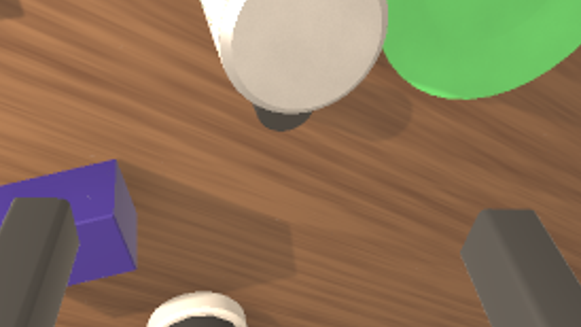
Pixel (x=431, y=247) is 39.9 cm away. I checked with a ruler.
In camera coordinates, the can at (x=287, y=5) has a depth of 16 cm.
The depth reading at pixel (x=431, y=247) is 39.9 cm.
